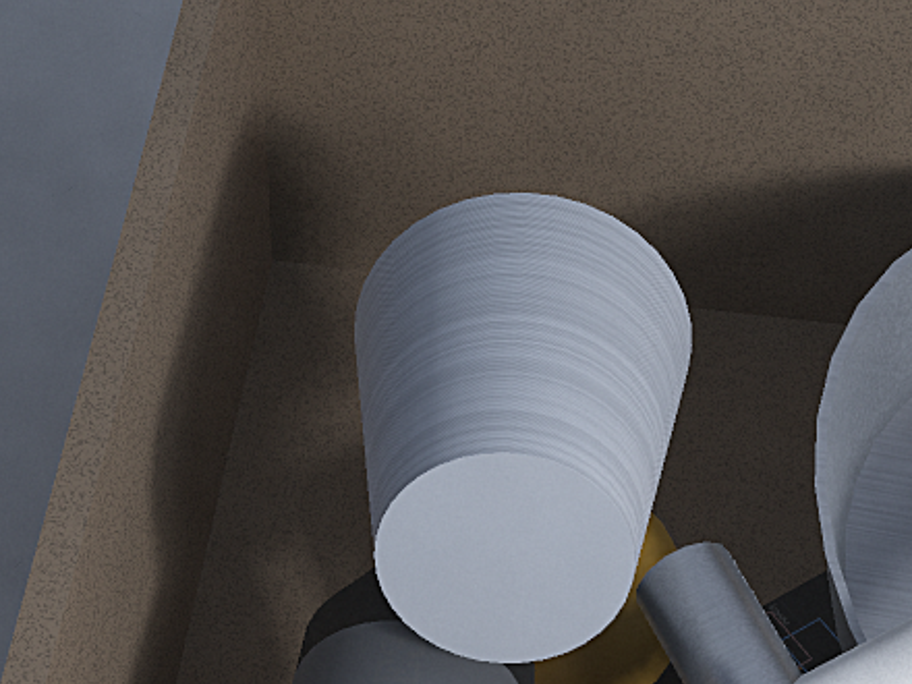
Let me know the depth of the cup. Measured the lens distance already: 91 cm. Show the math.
Depth = 91.0 cm (given)
Answer: 91.0 cm
